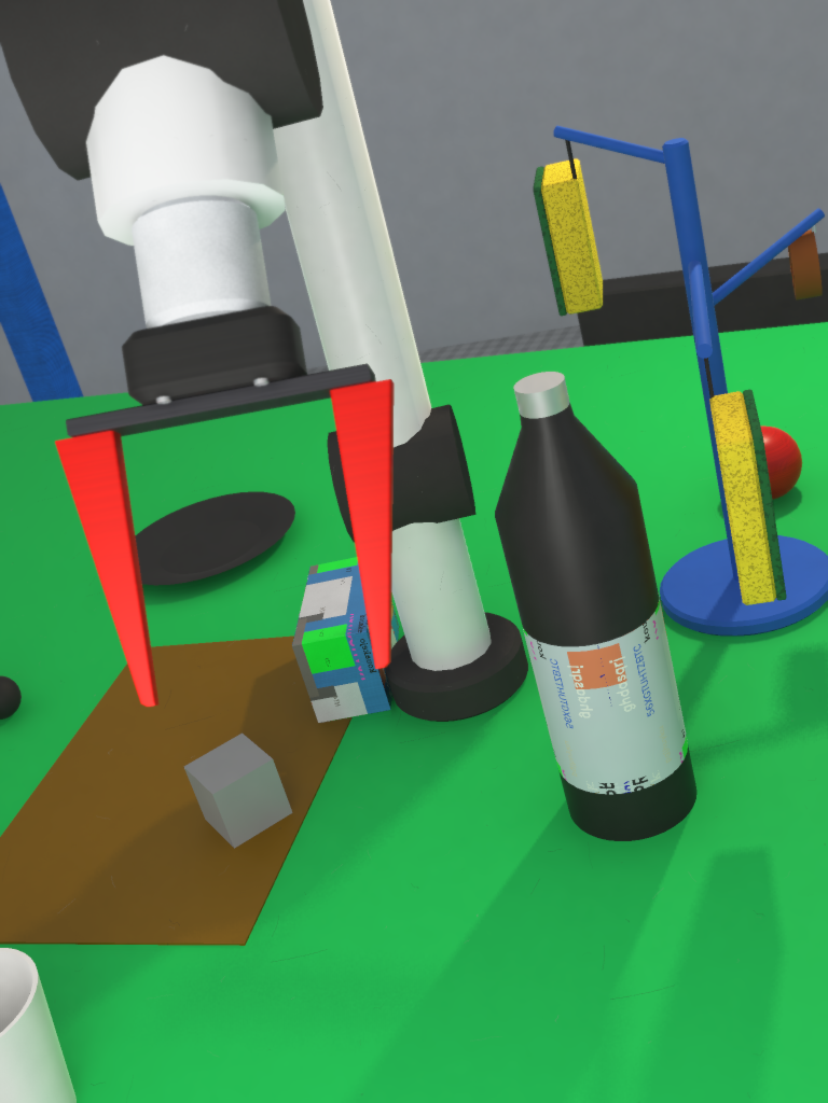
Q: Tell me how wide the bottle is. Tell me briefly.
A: About 8.5 centimetres.
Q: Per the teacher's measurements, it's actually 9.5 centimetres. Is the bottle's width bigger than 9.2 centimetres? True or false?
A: true
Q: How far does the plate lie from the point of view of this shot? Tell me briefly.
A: 165.2 centimetres.
